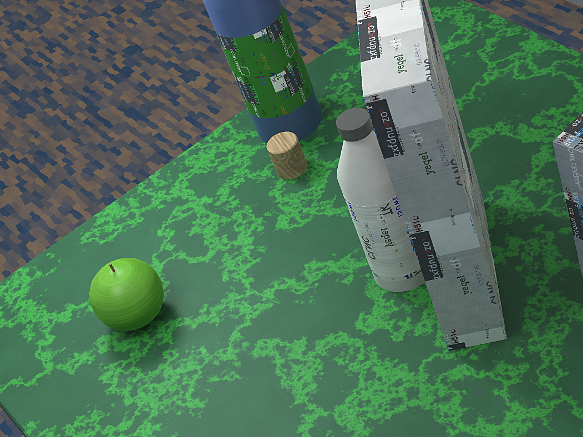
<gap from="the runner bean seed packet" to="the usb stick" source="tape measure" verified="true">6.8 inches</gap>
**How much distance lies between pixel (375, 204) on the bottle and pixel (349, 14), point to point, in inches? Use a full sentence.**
Measured in 3D, the distance from pixel (375, 204) on the bottle to pixel (349, 14) is 82.1 inches.

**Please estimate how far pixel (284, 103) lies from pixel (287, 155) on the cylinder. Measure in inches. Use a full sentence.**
Measured point to point, pixel (287, 155) on the cylinder and pixel (284, 103) are 2.6 inches apart.

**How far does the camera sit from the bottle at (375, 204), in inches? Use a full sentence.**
The bottle at (375, 204) has a depth from the camera of 47 inches.

